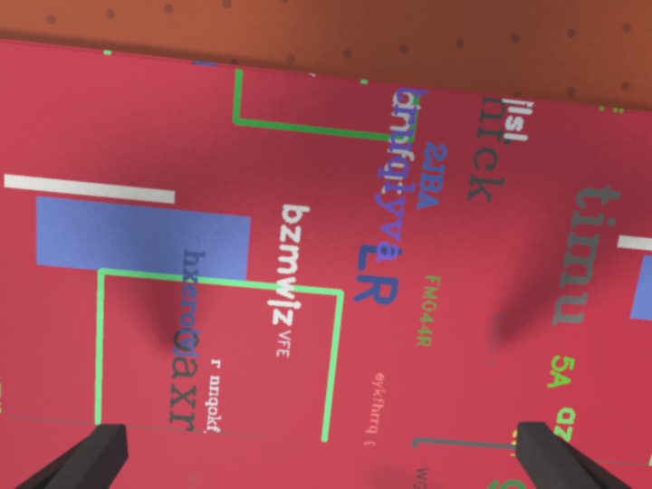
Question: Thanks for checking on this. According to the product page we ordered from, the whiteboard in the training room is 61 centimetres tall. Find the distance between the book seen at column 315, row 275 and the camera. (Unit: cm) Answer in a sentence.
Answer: The book seen at column 315, row 275 sits 12.4 centimetres from the camera.

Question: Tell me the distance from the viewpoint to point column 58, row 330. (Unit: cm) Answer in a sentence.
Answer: In camera coordinates, point column 58, row 330 has a depth of 12.5 centimetres.

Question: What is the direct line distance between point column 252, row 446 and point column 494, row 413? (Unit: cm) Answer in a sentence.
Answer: Measured point to point, point column 252, row 446 and point column 494, row 413 are 6.7 centimetres apart.

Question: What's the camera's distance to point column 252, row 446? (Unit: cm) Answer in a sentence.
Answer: The depth at point column 252, row 446 is 13.3 centimetres.

